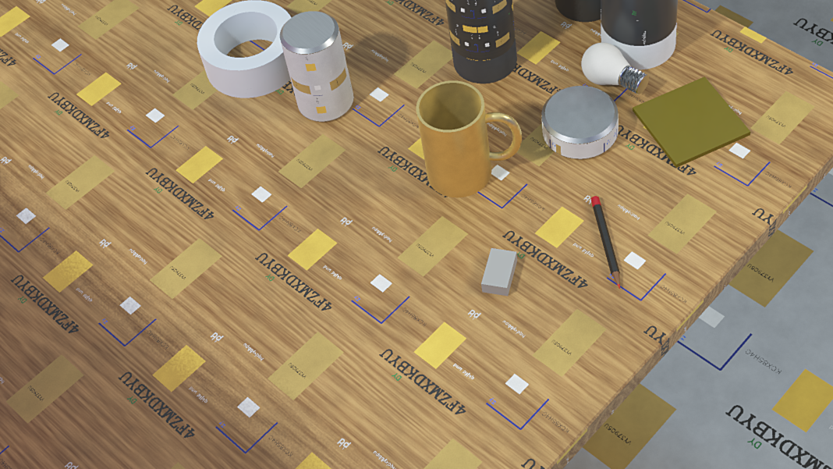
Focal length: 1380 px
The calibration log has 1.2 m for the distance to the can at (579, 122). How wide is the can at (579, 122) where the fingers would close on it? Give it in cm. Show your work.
Distance from the camera ≈ 120.0 cm (your figure)
Edge pixels: (542, 122), (618, 122)
Size in pixels = 618 − 542 = 76 px
True size = distance from the camera × size in pixels / focal length = 120.0 × 76 / 1380 = 6.6 cm
